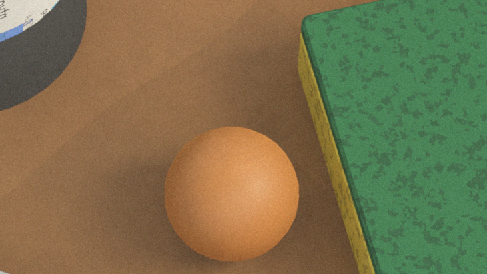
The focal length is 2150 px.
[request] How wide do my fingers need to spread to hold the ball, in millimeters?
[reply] ~39 mm
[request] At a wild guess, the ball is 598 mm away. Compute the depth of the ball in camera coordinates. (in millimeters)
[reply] ~615 mm
